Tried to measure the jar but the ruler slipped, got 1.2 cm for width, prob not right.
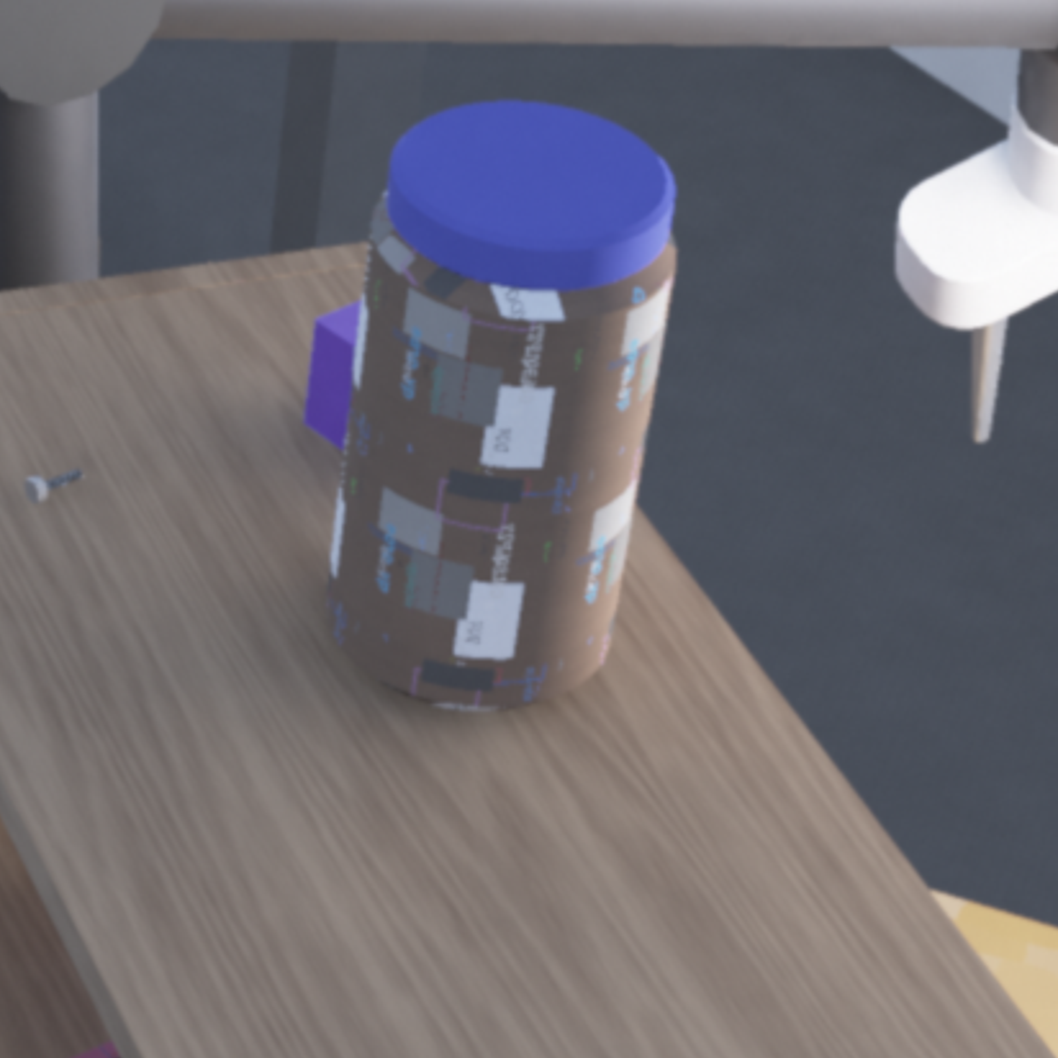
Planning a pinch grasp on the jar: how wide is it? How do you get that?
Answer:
Distance from the camera ~ 104.4 cm
Edges: (353, 385), (645, 427)
Size in pixels = sqrt((645 - 353)**2 + (427 - 385)**2) = 295 px
Focal length ~ 4110 px
Real size = distance from the camera * size in pixels / focal length = 104.4 * 295 / 4110 = 7.5 cm
